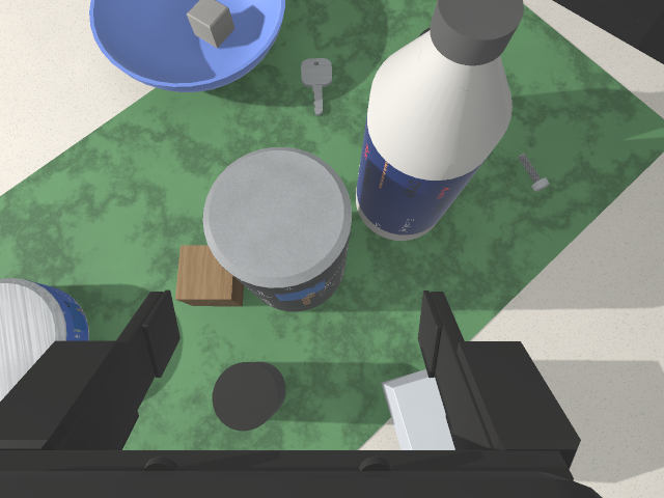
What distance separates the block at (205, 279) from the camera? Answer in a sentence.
It's 27.2 cm away.
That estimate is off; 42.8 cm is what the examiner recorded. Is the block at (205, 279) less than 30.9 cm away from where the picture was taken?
No.
